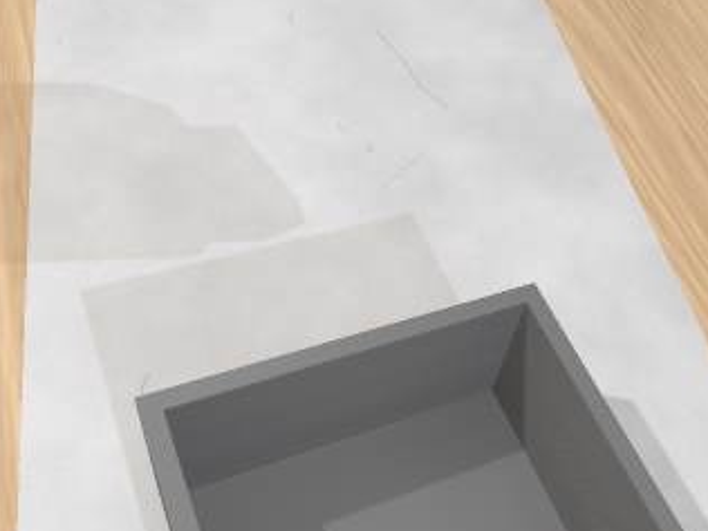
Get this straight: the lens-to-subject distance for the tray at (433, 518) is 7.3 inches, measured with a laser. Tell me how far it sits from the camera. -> 7.3 inches
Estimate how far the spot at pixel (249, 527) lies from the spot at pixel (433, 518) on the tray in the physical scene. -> 1.5 inches
